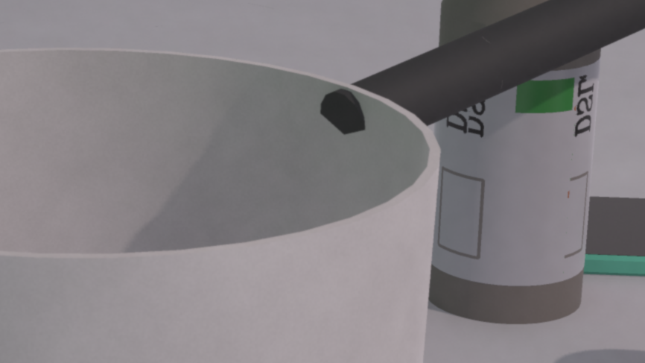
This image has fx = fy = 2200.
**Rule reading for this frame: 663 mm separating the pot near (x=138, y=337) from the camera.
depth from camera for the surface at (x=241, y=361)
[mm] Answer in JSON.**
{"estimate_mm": 678}

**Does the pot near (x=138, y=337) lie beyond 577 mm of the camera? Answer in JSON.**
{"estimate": true}

